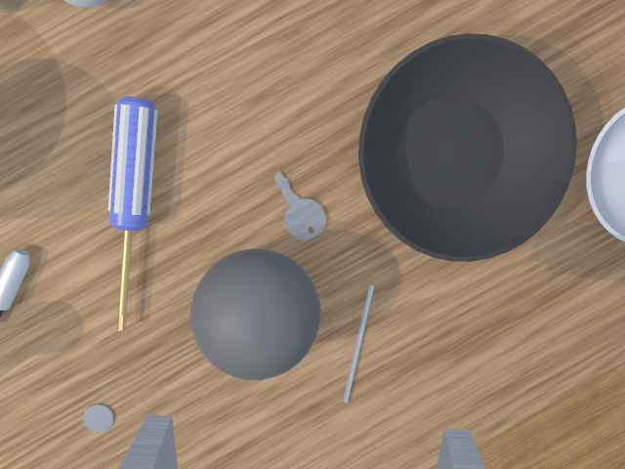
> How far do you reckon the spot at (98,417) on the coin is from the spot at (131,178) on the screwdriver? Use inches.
6.3 inches
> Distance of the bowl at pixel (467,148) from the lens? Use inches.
12.7 inches
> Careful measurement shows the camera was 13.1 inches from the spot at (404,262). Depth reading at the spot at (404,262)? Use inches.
13.1 inches
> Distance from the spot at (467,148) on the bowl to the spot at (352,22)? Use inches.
4.1 inches
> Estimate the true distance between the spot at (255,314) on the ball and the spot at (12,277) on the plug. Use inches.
6.2 inches
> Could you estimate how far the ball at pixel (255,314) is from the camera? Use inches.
10 inches
